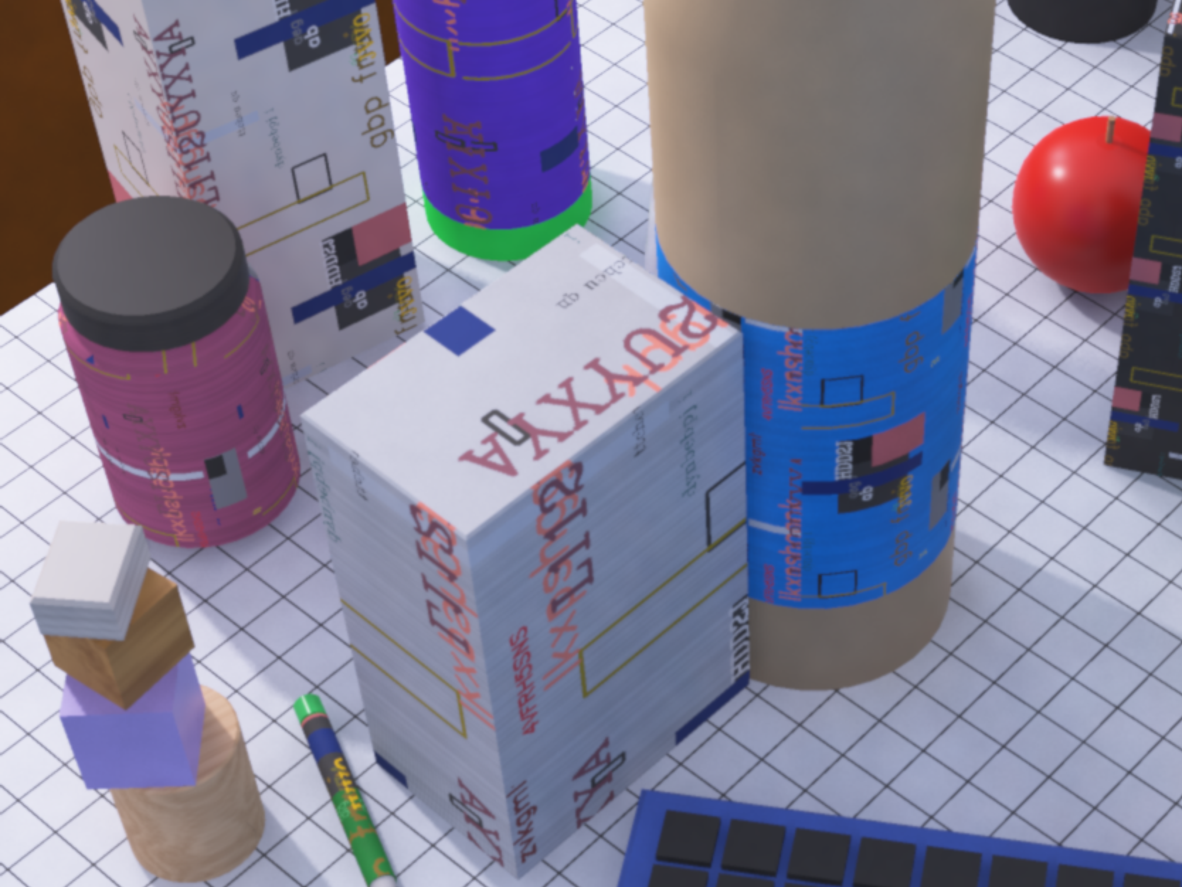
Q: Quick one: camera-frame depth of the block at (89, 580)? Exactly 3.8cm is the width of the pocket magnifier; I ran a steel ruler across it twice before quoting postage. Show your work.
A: Physical size ≈ 2.5 cm
Opposite edges: (43, 564), (137, 595)
Size in the image = sqrt((137 - 43)^2 + (595 - 564)^2) = 99 px
Focal length ≈ 2530 px
Distance from the camera = focal length * physical size / size in the image = 2530 * 2.5 / 99 = 63.9 cm
